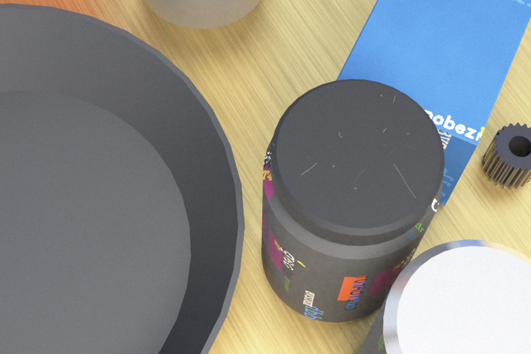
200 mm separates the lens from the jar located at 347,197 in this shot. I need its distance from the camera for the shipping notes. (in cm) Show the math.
Depth = 20.0 cm (given)
No estimate is needed, so the answer is 20.0 cm.
